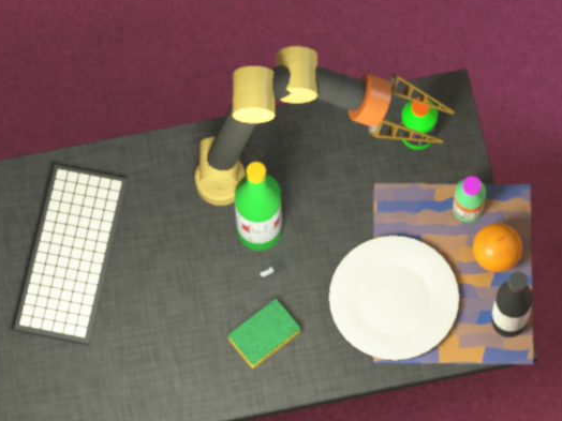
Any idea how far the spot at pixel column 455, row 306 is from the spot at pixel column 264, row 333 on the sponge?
Approx. 0.3 meters.
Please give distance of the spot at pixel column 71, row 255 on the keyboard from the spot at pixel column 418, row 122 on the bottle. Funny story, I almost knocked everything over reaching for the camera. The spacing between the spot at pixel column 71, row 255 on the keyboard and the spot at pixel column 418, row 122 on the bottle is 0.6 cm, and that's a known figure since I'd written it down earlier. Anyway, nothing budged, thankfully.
0.6 cm can't be right. It looks like about 0.6 meters.
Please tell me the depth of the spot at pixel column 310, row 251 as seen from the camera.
Approx. 4.9 meters.
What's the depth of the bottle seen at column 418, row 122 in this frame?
Approx. 4.8 meters.
